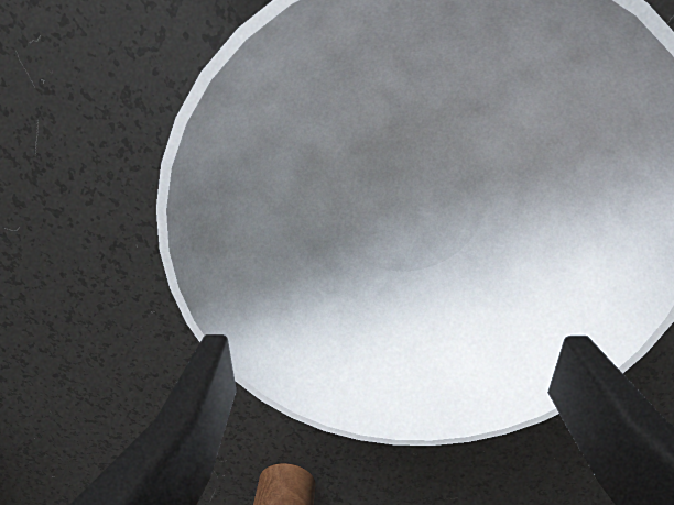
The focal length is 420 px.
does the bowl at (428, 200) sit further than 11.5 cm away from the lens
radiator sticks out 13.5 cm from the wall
yep
